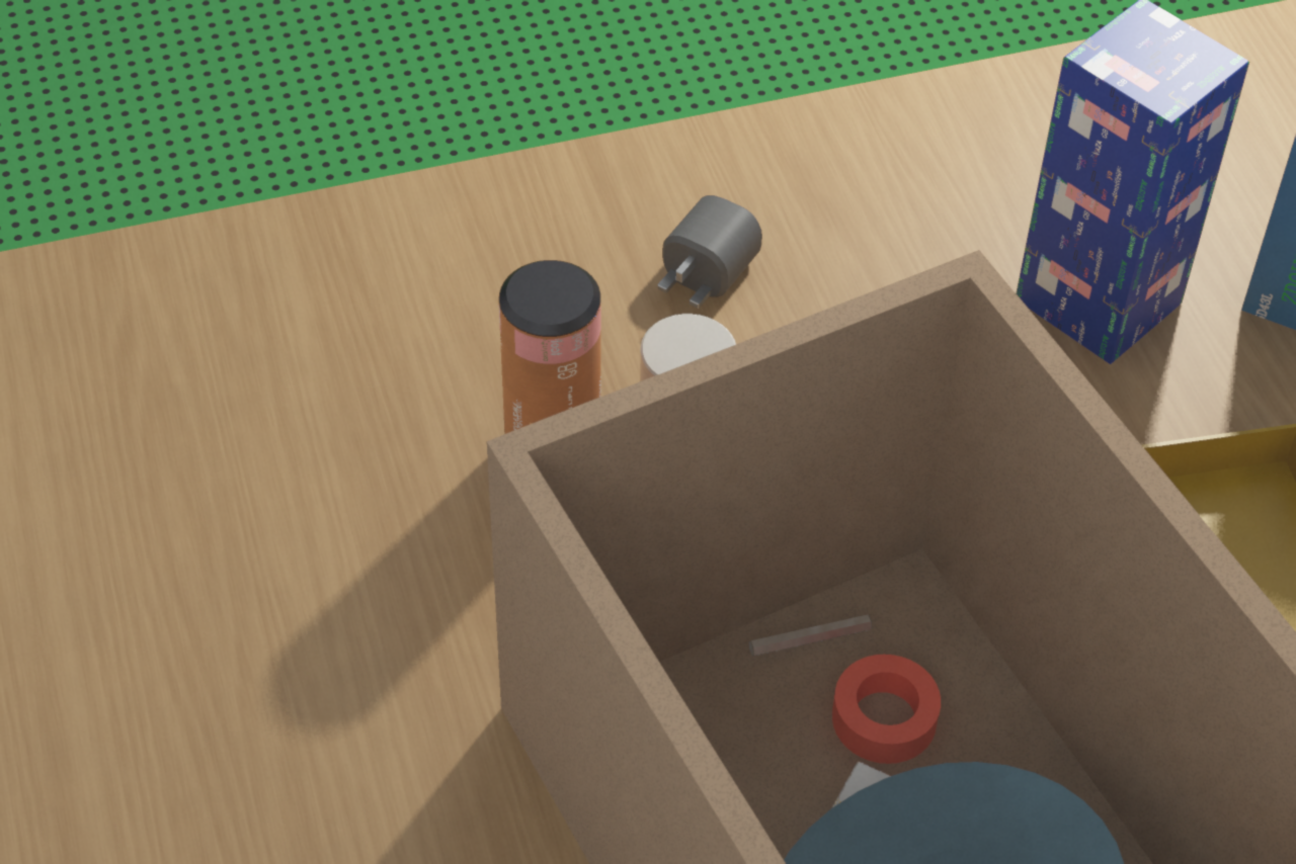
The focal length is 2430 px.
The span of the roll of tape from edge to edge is 5 cm.
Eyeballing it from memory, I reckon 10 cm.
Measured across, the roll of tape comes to 5 cm.
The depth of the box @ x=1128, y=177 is 131 cm.
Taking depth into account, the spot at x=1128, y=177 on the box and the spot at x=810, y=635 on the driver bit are 30 cm apart.
